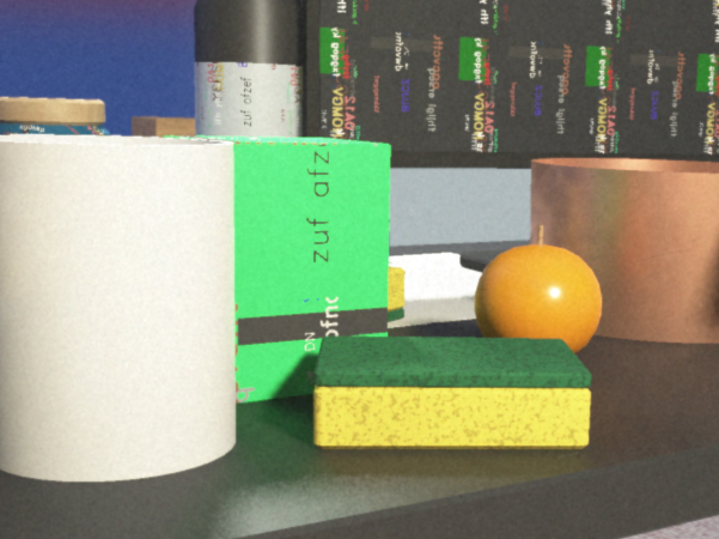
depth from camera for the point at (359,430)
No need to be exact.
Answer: Depth: 42 cm.
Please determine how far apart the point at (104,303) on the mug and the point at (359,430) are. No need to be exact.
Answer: About 10 cm.
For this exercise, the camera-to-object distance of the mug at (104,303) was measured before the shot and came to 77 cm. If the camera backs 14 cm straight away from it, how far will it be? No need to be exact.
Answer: That would be 91 cm.
